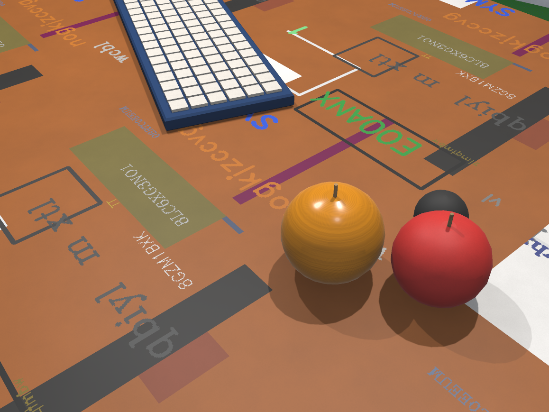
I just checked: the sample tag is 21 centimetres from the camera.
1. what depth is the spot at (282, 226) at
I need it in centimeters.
40.4 centimetres.
